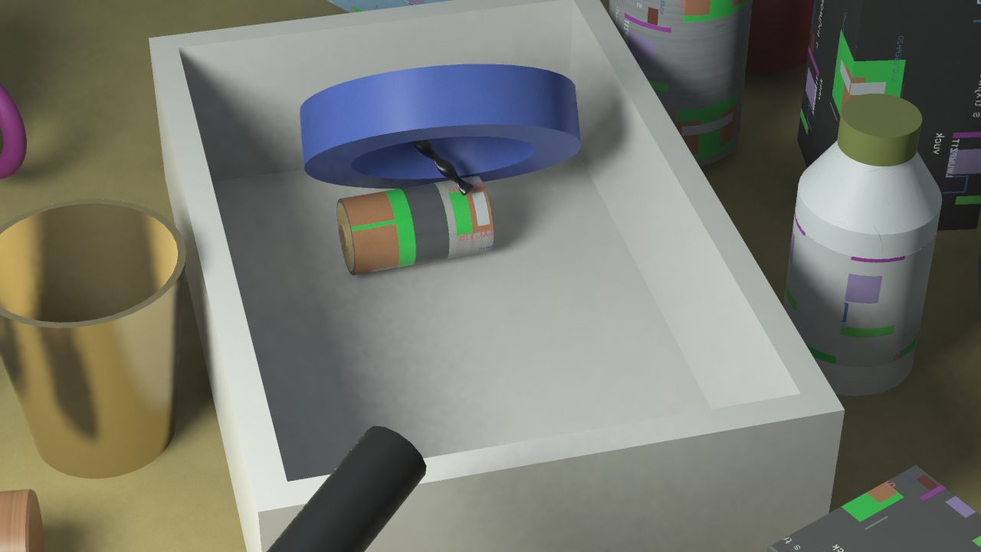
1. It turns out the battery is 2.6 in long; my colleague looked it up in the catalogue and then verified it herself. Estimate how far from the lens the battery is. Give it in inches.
The depth is 32.9 in.
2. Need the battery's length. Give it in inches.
2.6 in end to end.
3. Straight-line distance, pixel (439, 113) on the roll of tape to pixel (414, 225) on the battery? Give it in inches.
I get 3.3 in.
